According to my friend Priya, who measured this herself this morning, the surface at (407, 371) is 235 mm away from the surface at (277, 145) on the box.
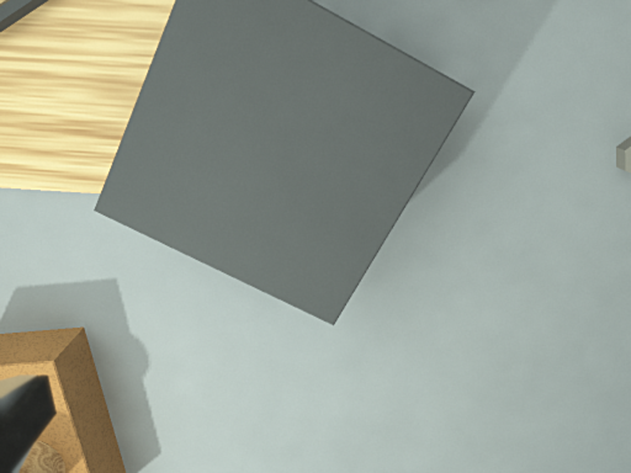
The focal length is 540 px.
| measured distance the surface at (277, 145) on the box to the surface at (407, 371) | 235 mm |
